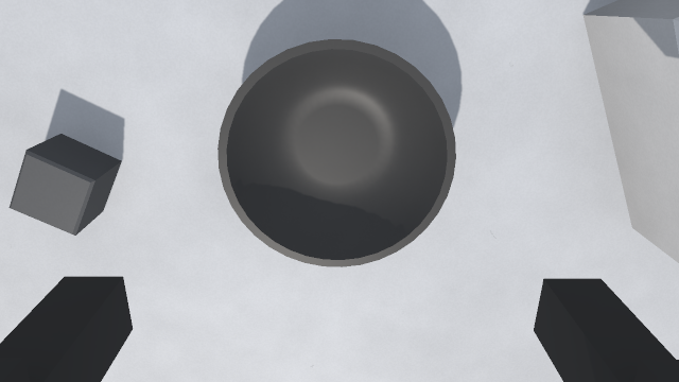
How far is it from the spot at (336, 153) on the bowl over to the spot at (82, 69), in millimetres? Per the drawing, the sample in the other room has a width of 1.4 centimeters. Somewhere around 100 mm.
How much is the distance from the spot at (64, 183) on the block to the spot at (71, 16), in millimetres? My estimate is 60 mm.
